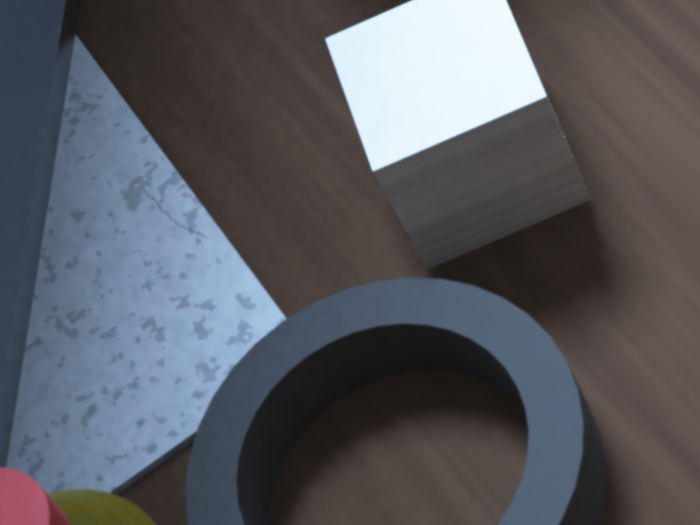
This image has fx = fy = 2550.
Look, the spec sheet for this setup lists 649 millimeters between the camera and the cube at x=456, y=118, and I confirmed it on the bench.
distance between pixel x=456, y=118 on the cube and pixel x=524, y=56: 24 millimeters.
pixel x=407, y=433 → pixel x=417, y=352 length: 21 millimeters.
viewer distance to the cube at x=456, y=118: 649 millimeters.
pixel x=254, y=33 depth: 752 millimeters.
